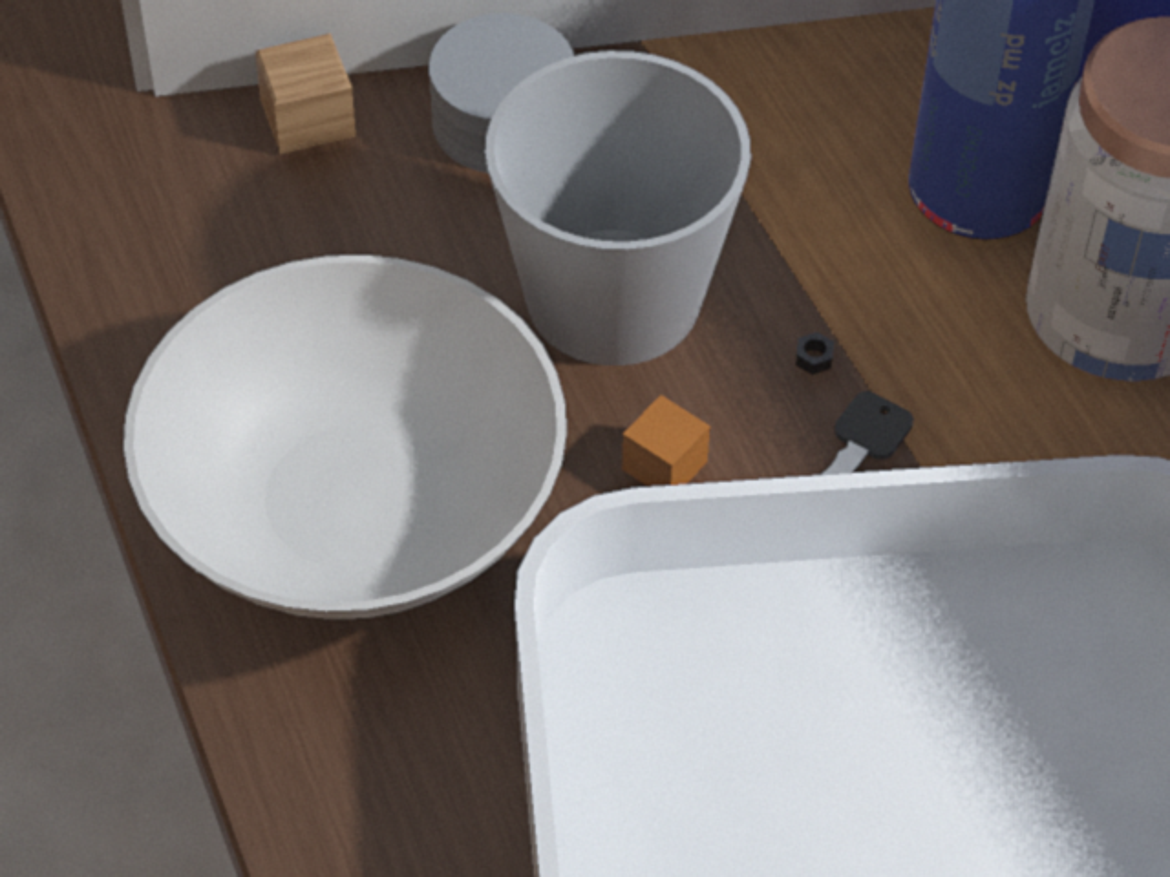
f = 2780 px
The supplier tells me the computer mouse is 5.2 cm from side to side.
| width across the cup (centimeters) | 8.4 |
